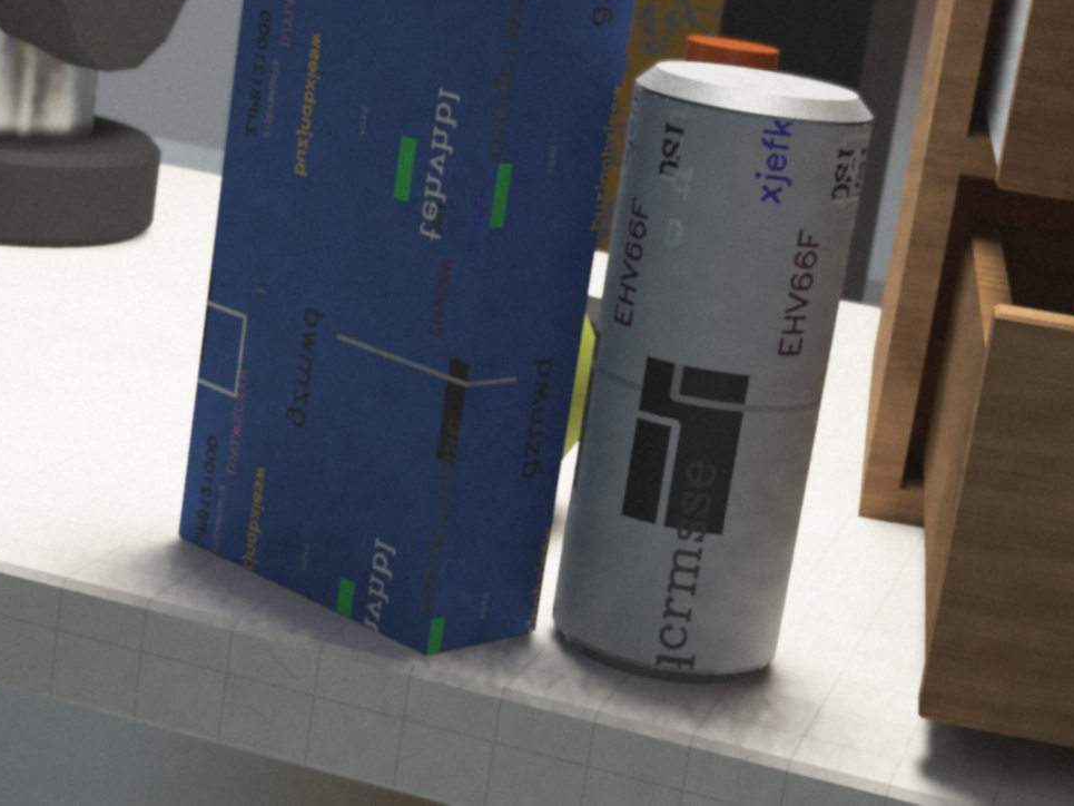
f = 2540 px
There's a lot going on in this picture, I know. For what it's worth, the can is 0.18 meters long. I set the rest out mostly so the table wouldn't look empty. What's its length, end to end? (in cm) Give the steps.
Physical size = 18.0 cm (from the question)
Answer: 18.0 cm
